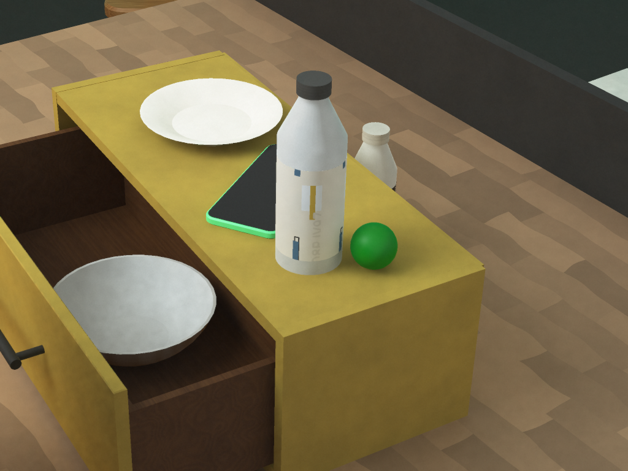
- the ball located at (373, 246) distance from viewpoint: 46 inches.
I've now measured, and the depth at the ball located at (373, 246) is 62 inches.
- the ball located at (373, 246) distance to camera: 62 inches.
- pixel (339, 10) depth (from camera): 105 inches.
